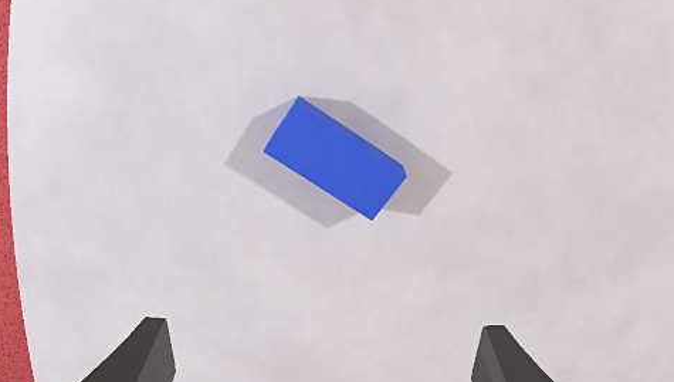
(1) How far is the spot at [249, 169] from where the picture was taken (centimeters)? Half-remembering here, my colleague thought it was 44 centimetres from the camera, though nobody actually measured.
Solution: around 30.2cm
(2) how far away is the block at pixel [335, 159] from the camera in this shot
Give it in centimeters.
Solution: around 27.9cm
